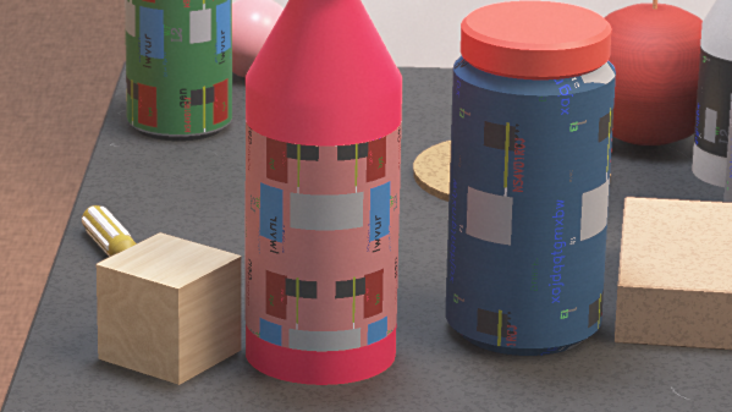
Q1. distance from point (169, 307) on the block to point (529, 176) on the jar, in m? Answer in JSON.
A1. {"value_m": 0.154}

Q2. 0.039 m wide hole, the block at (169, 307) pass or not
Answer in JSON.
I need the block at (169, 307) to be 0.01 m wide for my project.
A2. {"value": false}

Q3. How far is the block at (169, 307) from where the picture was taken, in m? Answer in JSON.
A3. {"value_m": 1.135}

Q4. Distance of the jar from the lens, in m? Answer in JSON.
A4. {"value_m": 1.132}

